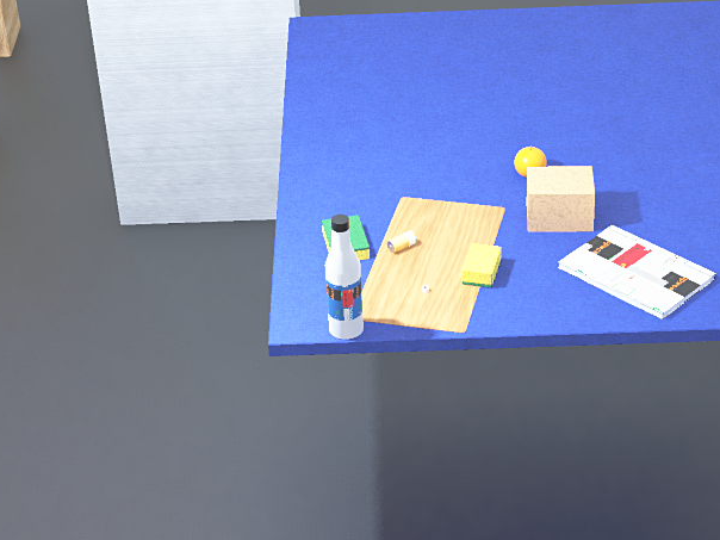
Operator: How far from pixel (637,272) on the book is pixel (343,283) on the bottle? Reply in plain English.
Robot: 1.8 feet
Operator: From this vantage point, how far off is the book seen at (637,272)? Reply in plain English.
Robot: Its depth is about 10 feet.
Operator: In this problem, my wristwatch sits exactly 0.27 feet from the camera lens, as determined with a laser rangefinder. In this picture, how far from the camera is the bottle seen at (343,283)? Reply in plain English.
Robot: Its depth is about 9.4 feet.
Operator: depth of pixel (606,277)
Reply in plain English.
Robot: It's roughly 10 feet from the lens.
